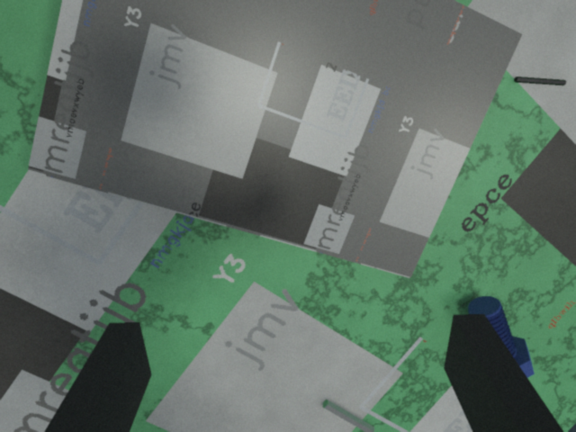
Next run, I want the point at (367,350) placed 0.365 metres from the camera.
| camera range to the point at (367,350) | 0.267 metres |
